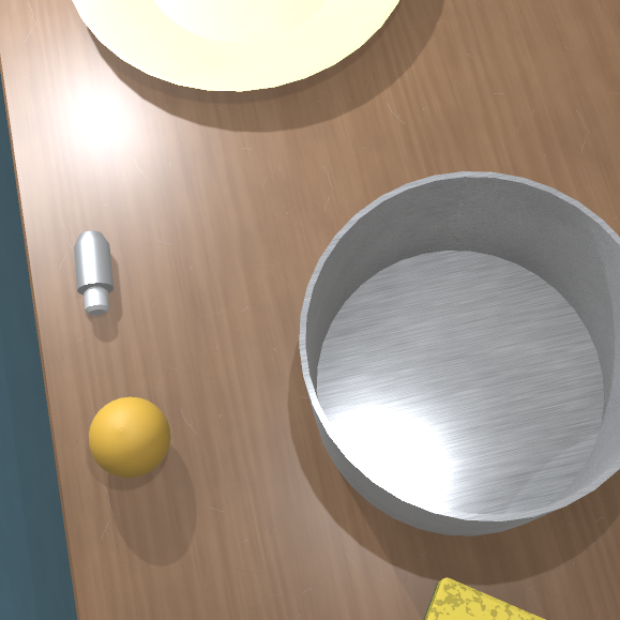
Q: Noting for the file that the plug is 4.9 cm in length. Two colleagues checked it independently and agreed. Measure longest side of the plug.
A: 4.9 cm
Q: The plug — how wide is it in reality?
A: approximately 2 cm
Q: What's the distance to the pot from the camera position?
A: approximately 54.2 cm
